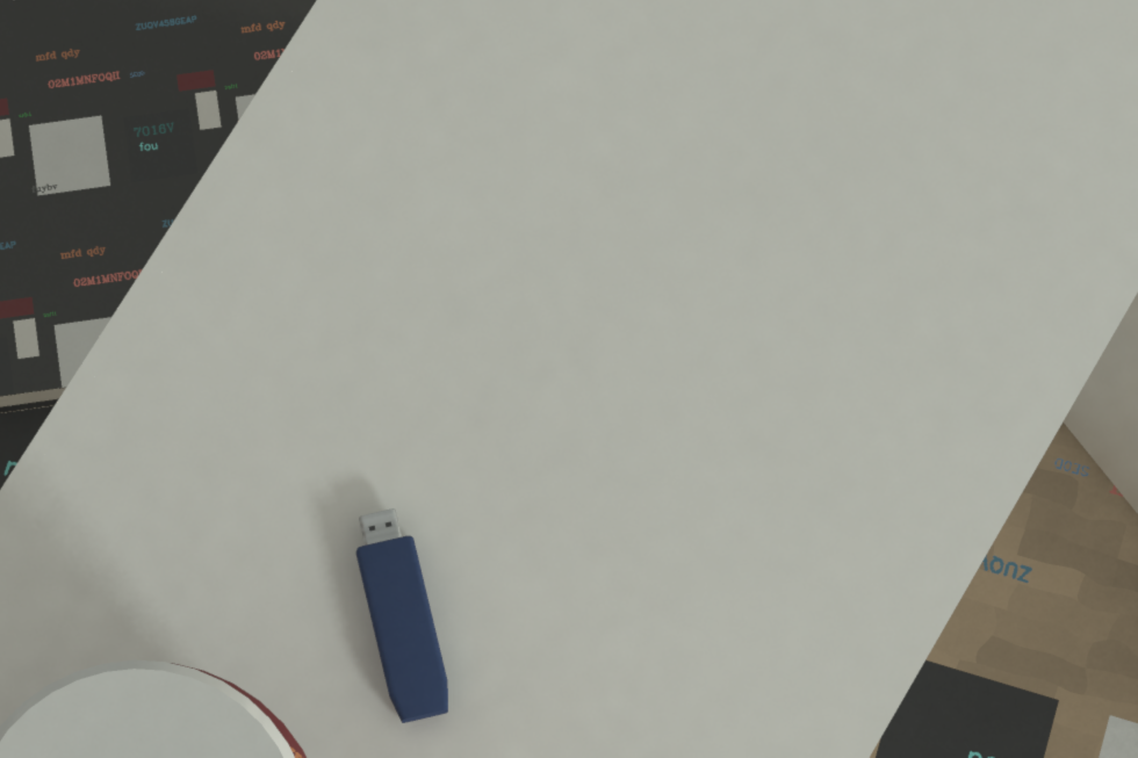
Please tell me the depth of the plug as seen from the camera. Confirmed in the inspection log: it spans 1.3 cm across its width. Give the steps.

Actual size = 1.3 cm (your figure)
Edge pixels: (371, 622), (430, 608)
Apparent size = sqrt((430 - 371)^2 + (622 - 608)^2) = 61 px
Focal length ≈ 4000 px
Distance from the camera = focal length * actual size / apparent size = 4000 * 1.3 / 61 = 85.2 cm
